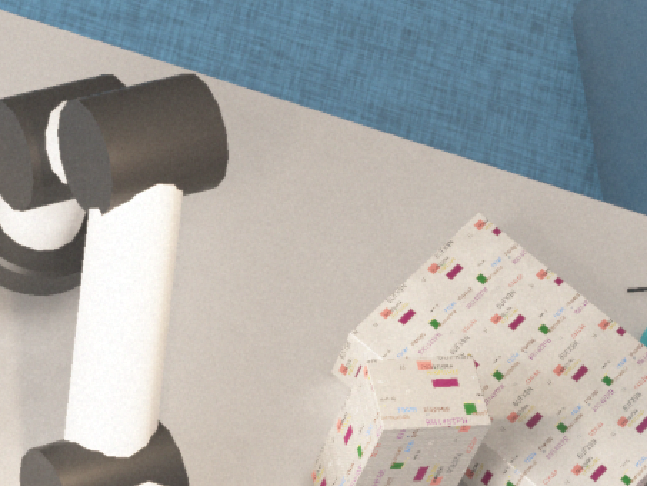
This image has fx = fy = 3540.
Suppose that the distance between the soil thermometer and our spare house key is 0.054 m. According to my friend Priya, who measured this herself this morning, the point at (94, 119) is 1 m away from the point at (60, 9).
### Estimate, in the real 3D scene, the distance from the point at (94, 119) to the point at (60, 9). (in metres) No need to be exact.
1

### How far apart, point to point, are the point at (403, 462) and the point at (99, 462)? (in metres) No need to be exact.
0.2

